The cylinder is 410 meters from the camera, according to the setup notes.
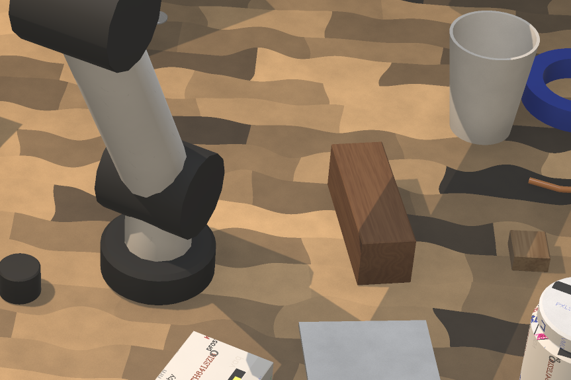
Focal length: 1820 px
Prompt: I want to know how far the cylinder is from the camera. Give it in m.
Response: About 1.55 meters, going by the photo. Is 410 meters a typo?

